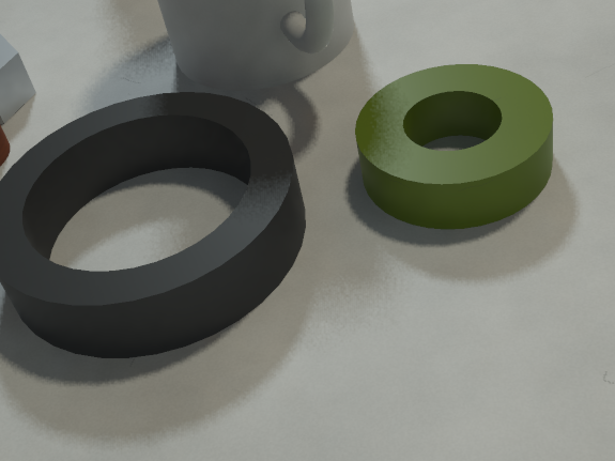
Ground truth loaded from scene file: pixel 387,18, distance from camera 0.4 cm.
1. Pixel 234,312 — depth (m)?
approx. 0.283m
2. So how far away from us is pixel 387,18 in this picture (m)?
I think there's been a mix-up: it looks like 0.397m, not 0.4 cm.
